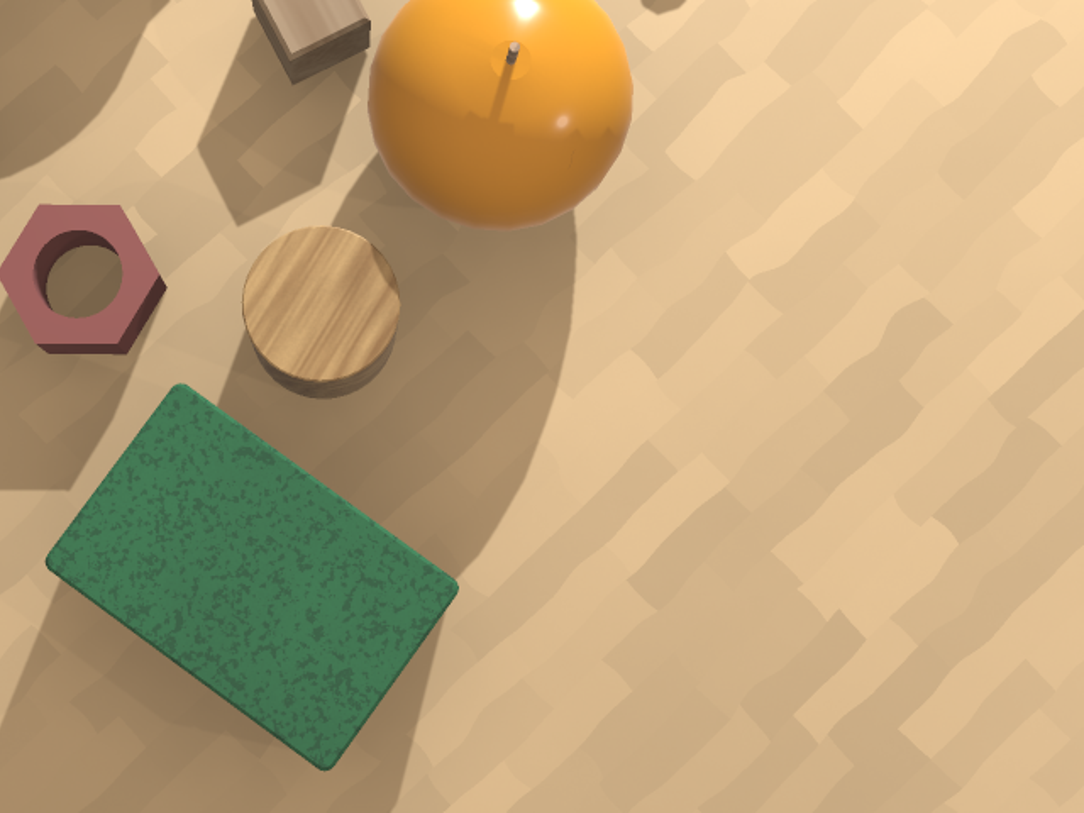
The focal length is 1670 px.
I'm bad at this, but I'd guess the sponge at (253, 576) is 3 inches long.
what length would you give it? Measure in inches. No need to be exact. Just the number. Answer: 4
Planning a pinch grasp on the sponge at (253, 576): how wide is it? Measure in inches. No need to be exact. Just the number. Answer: 2
